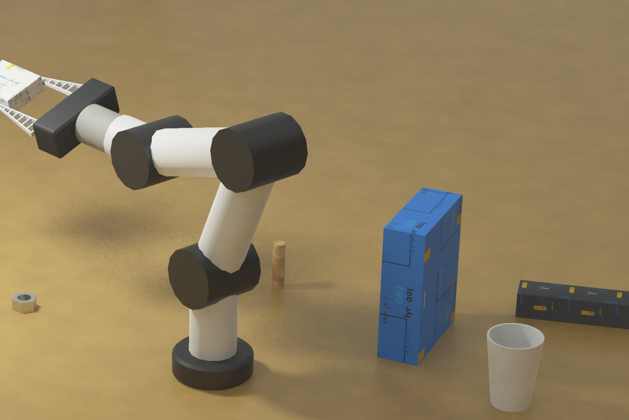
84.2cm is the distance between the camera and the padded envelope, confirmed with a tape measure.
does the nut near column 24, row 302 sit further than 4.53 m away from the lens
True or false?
false
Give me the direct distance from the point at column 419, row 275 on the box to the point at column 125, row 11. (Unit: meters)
1.57 m
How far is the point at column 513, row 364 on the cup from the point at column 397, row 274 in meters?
0.22 m
